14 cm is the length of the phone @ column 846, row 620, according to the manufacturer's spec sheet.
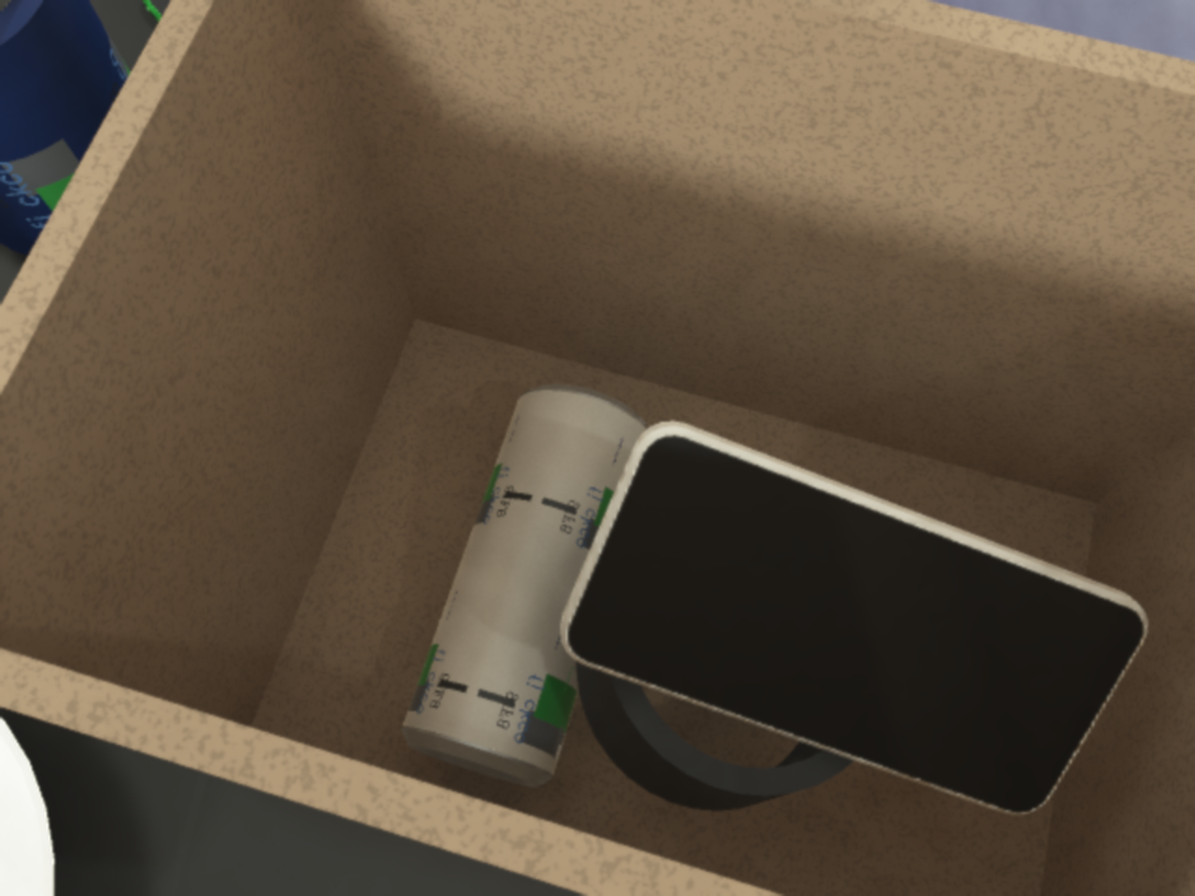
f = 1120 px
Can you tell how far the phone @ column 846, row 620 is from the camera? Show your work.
Real size ≈ 14.0 cm (from the question)
Opposite edges: (599, 530), (1095, 721)
Size in the image = sqrt((1095 - 599)^2 + (721 - 530)^2) = 532 px
Depth = focal length * real size / size in the image = 1120 * 14.0 / 532 = 29.5 cm
